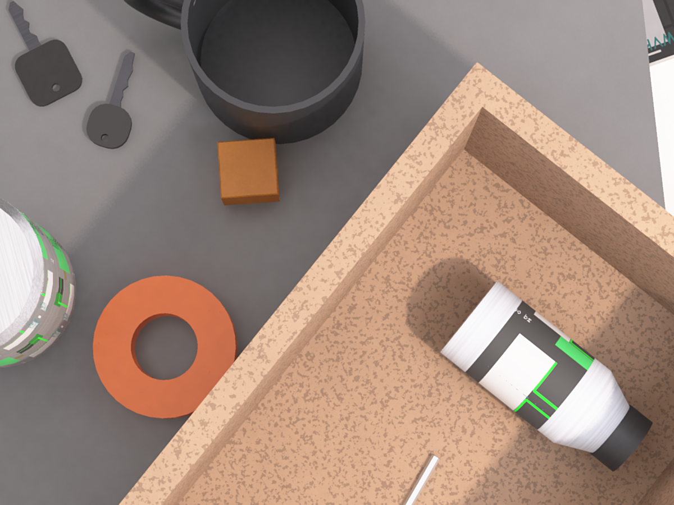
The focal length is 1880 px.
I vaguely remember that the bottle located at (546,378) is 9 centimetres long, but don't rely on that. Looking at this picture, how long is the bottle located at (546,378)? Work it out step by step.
Depth ≈ 87.0 cm
Edges: (468, 316), (635, 449)
Size in the image = √((635 - 468)² + (449 - 316)²) = 213 px
Physical size = depth × size in the image / focal length = 87.0 × 213 / 1880 = 9.9 cm
